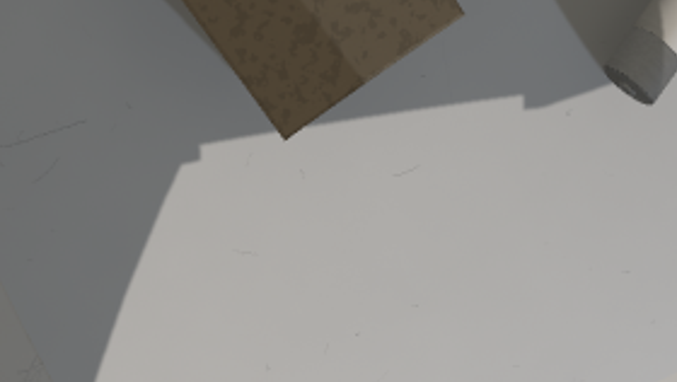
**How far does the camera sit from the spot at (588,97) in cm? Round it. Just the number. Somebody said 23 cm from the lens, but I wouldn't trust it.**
22

